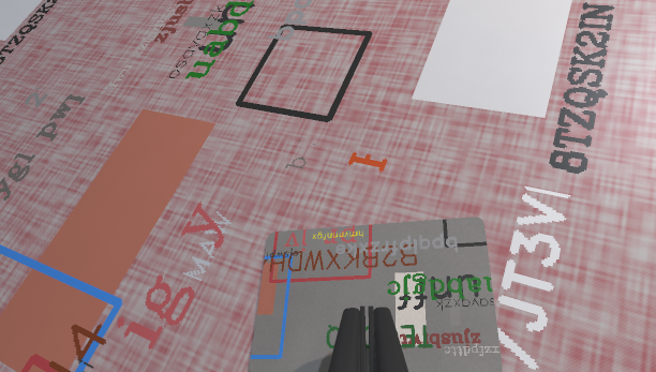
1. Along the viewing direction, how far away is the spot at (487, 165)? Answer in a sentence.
Measured from the camera, the spot at (487, 165) is 15.4 cm away.
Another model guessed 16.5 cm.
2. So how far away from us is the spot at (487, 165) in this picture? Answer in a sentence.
The spot at (487, 165) has a depth from the camera of 15.4 cm.
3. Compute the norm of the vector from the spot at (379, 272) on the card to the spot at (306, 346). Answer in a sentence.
Measured in 3D, the distance from the spot at (379, 272) on the card to the spot at (306, 346) is 3.6 cm.
